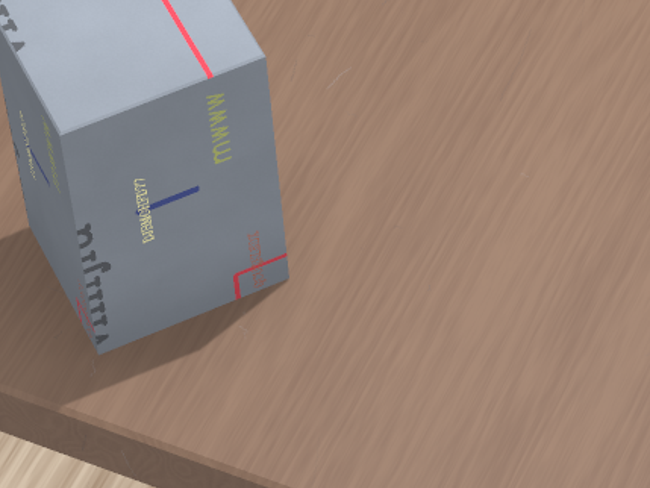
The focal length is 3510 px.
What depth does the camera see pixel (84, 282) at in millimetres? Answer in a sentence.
The z-distance from the camera to pixel (84, 282) is 1210 millimetres.
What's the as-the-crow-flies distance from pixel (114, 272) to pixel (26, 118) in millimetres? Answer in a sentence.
Pixel (114, 272) and pixel (26, 118) are 61 millimetres apart.
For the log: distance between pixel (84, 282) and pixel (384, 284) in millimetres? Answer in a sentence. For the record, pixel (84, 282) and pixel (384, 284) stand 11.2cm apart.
Pixel (84, 282) and pixel (384, 284) are 112 millimetres apart.
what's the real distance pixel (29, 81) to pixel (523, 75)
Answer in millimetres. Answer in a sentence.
Between pixel (29, 81) and pixel (523, 75), the distance is 227 millimetres.
